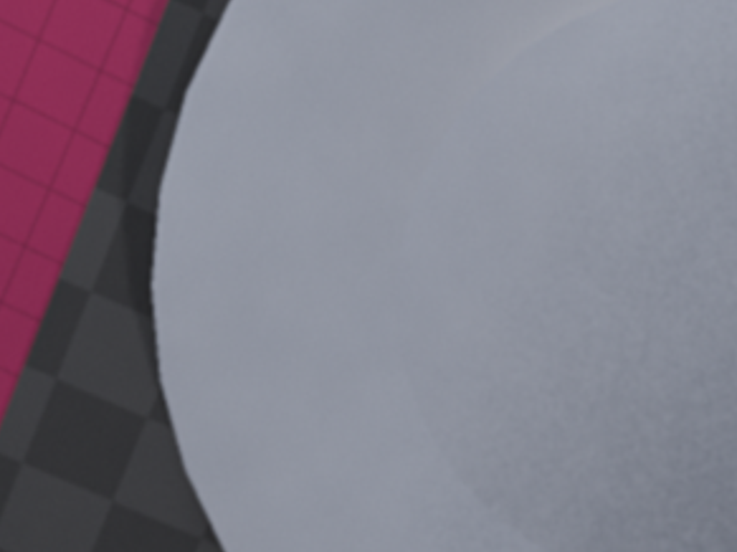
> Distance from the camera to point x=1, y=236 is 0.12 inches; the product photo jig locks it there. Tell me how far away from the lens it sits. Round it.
Roughly 12 inches. The 0.12 inches figure must have the wrong number or unit.
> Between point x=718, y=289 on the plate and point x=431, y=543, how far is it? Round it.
About 4 inches.
